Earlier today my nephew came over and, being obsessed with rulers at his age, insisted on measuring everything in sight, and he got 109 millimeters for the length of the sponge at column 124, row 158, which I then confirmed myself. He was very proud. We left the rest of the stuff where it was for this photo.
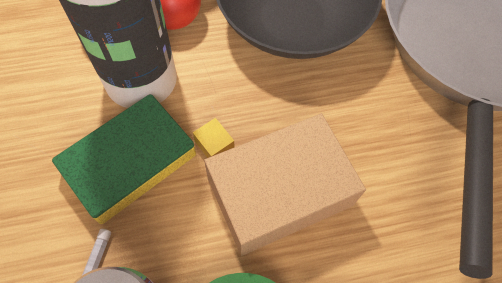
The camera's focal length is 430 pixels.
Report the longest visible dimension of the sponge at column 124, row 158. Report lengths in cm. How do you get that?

Real size = 10.9 cm (as stated)
So the length is 10.9 cm.
